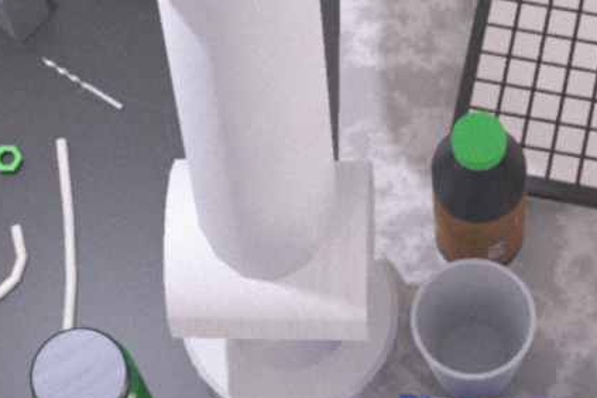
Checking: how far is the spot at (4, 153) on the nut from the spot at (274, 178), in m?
0.369 m
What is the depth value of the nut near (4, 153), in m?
1.603 m
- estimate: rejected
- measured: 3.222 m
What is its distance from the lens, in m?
3.222 m
